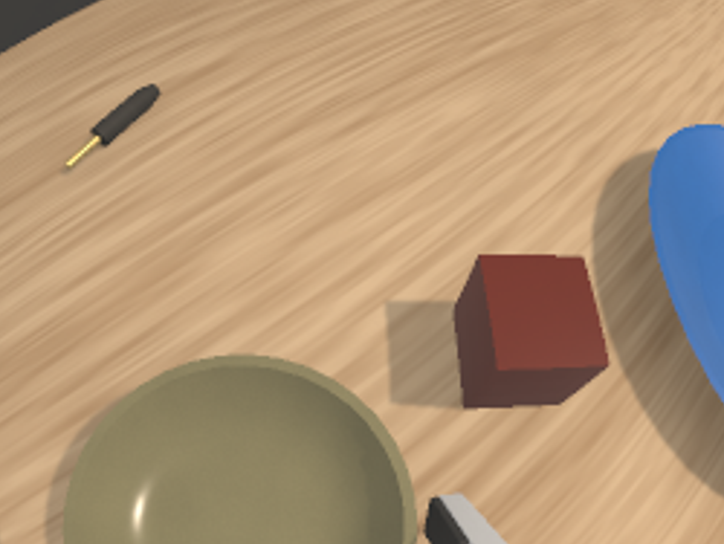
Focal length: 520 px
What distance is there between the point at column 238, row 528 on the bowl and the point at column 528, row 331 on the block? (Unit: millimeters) about 87 mm
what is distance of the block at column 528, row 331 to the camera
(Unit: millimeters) about 123 mm
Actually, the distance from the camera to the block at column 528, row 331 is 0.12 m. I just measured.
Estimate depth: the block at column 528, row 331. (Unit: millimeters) 120 mm
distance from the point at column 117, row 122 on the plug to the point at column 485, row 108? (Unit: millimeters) about 147 mm
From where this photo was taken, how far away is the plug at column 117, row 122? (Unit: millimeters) about 181 mm
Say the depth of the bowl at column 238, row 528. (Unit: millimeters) about 115 mm
